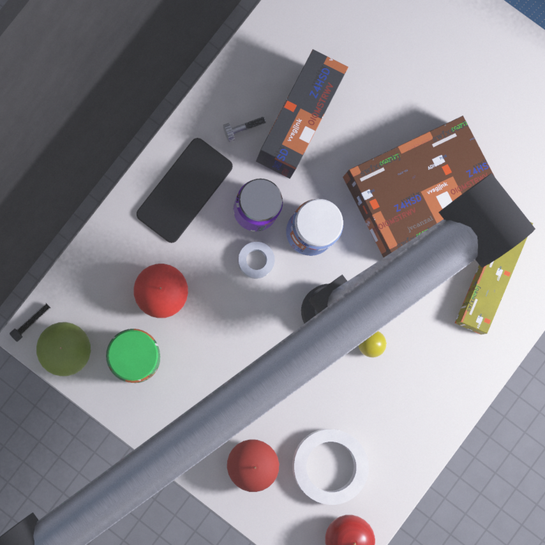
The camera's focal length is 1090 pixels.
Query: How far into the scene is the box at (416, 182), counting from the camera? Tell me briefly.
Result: That's 5.4 ft.
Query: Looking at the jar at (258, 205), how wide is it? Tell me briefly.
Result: 0.2 ft or so.
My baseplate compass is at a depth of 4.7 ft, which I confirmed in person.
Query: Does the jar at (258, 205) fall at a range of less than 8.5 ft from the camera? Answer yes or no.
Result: yes
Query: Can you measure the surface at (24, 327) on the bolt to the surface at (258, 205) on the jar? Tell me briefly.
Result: About 1.3 ft.
